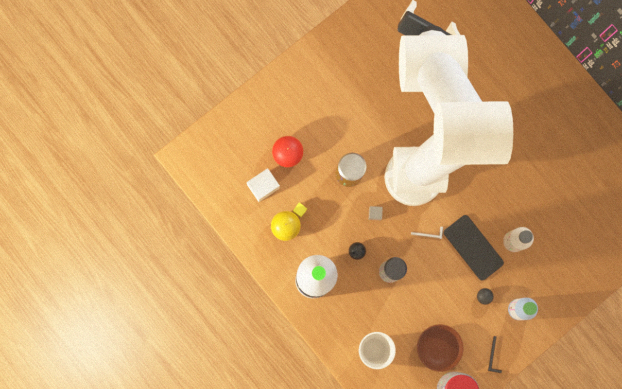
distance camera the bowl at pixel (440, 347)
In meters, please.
Depth: 2.57 m.

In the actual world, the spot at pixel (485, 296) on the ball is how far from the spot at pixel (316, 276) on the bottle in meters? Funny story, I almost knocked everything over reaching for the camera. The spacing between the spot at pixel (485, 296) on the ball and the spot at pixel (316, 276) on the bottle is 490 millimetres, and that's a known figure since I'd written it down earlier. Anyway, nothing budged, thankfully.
I get 0.49 m.

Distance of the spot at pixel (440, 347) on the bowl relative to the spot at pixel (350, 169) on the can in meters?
0.48 m

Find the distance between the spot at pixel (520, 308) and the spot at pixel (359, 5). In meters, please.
It comes to 0.83 m.

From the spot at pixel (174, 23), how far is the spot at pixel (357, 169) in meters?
1.26 m

